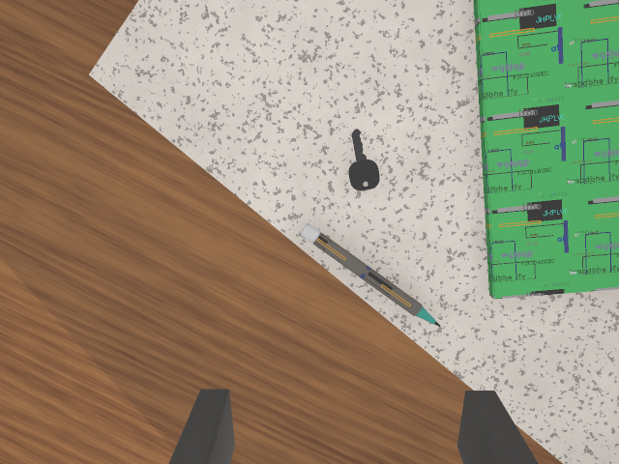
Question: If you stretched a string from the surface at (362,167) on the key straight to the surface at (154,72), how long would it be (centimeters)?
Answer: 17.2 cm

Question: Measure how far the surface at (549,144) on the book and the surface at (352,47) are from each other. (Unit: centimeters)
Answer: 15.5 cm

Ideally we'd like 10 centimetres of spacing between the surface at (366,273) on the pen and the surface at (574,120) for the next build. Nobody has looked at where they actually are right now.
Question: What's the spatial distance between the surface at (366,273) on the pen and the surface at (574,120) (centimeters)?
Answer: 18 cm

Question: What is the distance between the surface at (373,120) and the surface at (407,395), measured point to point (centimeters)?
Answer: 21.9 cm

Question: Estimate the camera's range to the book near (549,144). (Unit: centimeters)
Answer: 30.5 cm

